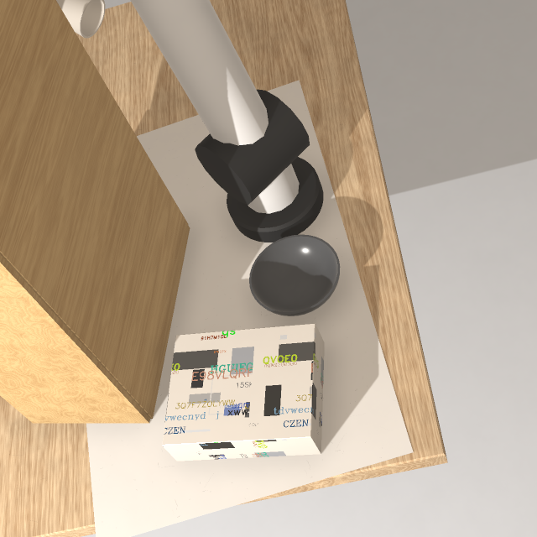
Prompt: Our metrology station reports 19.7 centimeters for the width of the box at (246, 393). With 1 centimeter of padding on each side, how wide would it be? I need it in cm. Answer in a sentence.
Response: That would be 21.7 centimeters.

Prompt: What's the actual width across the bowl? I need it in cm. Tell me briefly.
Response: 12.5 centimeters wide.

